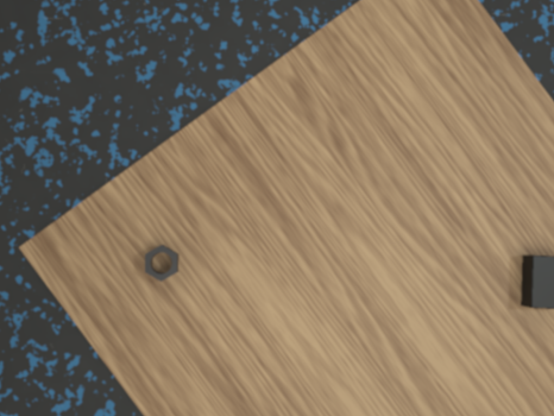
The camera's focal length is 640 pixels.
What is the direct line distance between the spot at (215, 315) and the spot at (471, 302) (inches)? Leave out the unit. 6.4
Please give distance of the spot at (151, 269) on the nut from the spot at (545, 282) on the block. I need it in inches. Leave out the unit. 9.5
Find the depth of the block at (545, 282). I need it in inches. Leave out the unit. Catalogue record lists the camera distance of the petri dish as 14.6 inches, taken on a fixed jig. 15.6
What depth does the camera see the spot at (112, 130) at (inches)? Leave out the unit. 15.6
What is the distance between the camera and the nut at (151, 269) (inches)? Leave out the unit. 15
